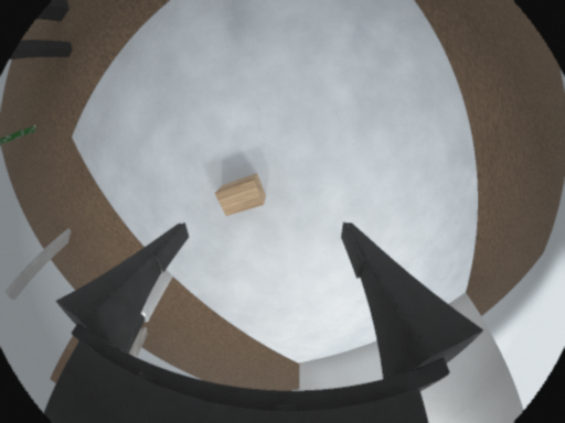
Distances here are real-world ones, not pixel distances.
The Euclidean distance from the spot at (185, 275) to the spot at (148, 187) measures 15 cm.
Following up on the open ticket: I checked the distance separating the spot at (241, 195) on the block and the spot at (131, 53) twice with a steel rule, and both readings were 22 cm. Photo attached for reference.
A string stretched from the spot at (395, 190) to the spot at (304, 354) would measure 43 cm.
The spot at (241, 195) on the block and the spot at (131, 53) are 22 cm apart.
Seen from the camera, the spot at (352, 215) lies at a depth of 21 cm.
